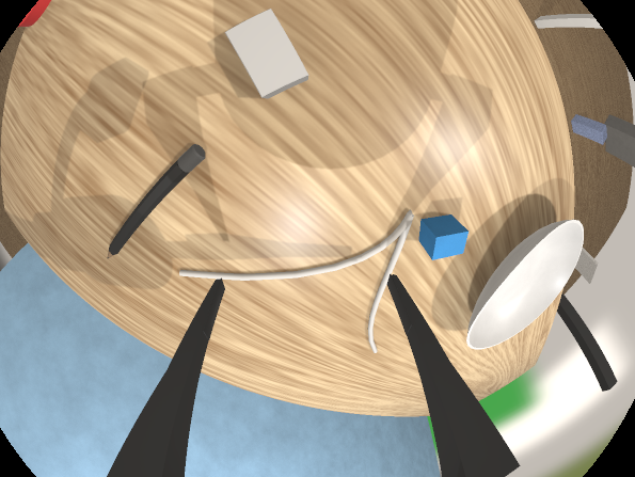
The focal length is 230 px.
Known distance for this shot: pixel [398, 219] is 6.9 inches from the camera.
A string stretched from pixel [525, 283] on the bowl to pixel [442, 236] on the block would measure 10.1 inches.
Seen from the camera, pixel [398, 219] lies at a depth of 6.9 inches.
